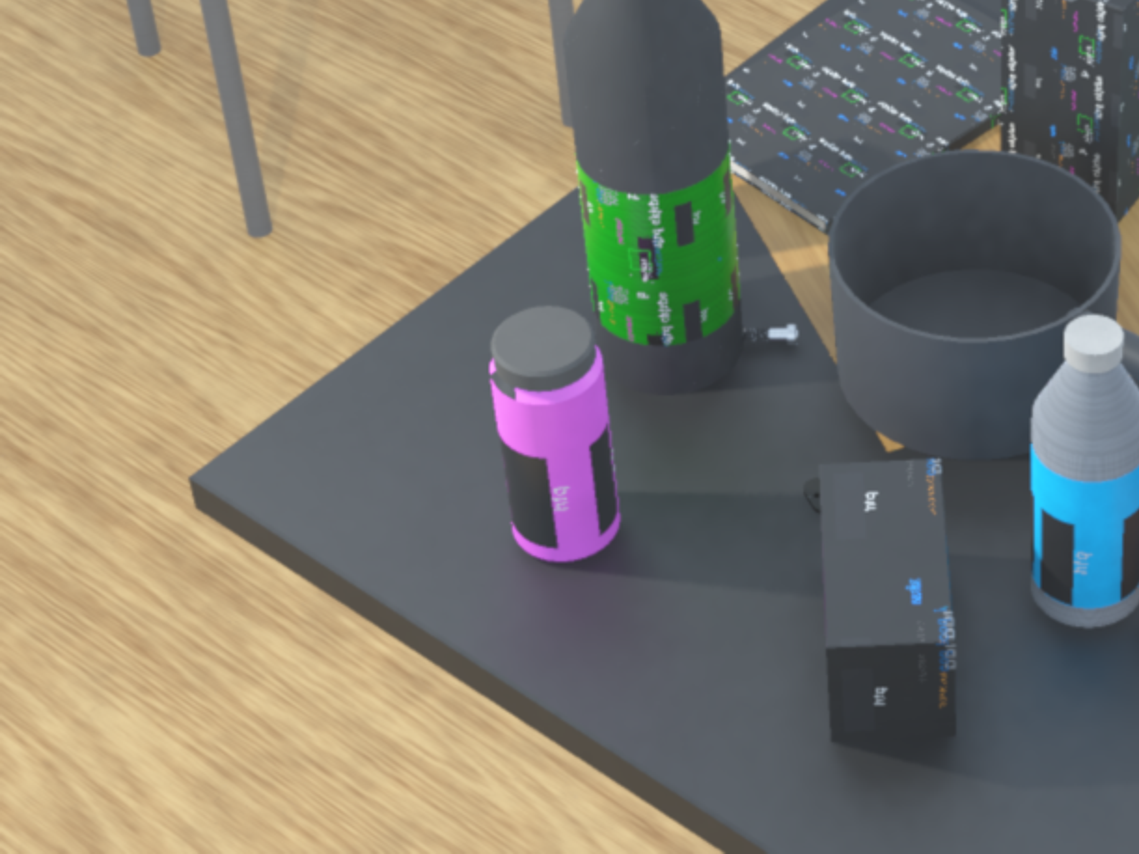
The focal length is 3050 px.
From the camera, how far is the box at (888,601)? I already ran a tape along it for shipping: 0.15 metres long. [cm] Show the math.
Physical size: about 15.0 cm, as given
Endpoints: (881, 461), (894, 737)
Apparent size = sqrt((894 - 881)^2 + (737 - 461)^2) = 276 px
Depth = focal length * physical size / apparent size = 3050 * 15.0 / 276 = 165.8 cm
